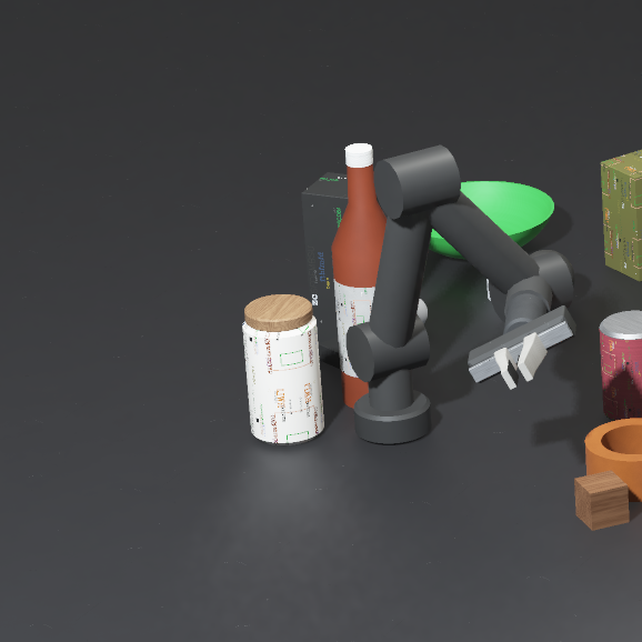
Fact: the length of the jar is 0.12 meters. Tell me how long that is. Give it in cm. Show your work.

Physical size = 12.0 cm (from the question)
There's nothing to calculate: the length is 12.0 cm.
